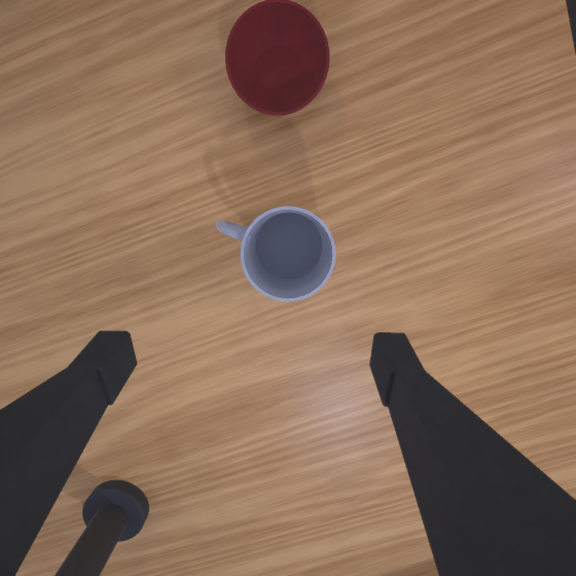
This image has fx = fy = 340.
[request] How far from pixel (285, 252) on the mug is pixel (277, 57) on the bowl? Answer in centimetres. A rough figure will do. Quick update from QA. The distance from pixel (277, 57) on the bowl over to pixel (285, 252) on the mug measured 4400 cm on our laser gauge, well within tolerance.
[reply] Roughly 22 cm. The 4400 cm figure must have the wrong number or unit.
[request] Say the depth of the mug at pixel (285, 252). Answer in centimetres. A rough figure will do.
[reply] ~42 cm
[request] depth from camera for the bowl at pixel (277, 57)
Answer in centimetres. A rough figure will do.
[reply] ~38 cm
